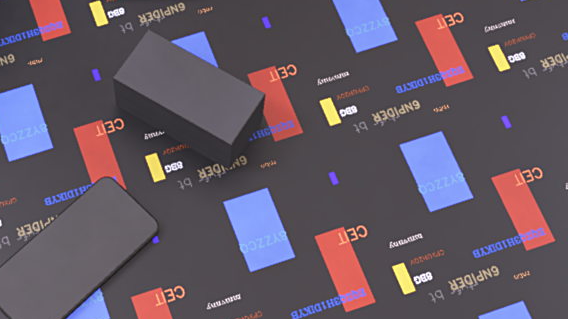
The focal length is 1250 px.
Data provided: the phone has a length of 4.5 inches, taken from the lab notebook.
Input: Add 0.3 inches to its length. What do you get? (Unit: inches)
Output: 4.8
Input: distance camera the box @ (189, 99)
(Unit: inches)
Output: 32.6
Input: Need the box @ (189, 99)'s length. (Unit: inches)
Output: 3.9
